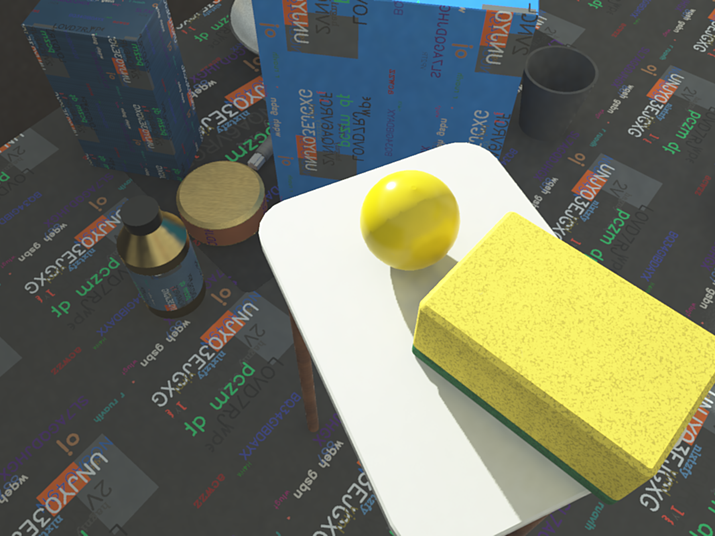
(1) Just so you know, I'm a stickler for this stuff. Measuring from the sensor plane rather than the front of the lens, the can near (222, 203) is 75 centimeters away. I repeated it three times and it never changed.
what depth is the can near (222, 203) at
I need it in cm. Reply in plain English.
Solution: The depth of the can near (222, 203) is 75 centimeters.
